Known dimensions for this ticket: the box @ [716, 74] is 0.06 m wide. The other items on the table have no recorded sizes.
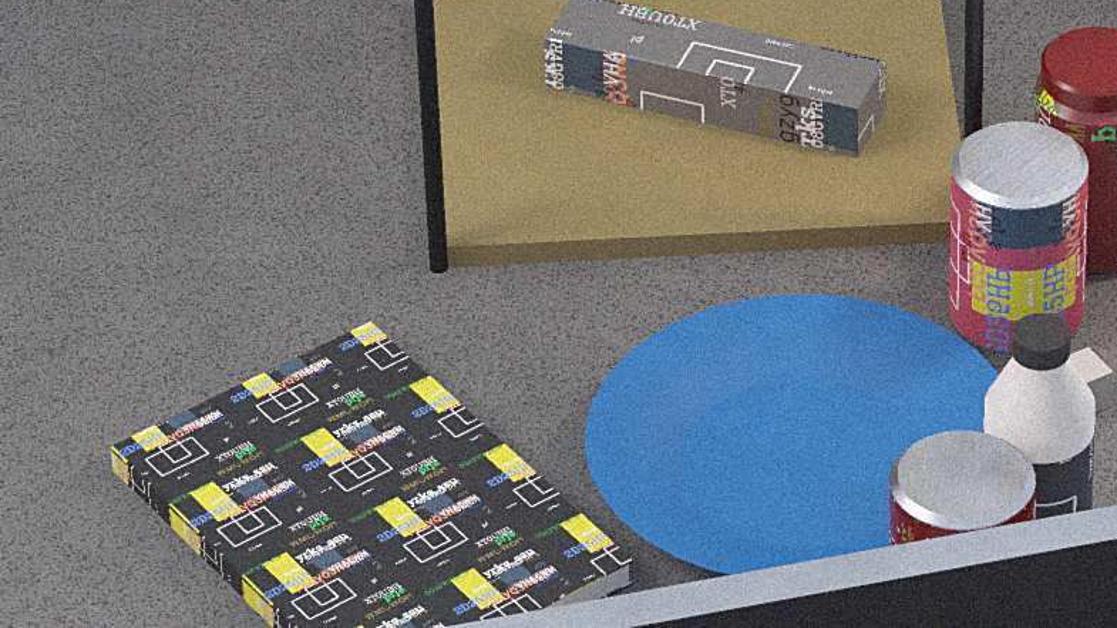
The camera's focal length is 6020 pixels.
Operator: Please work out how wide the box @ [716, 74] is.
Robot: 0.06 m
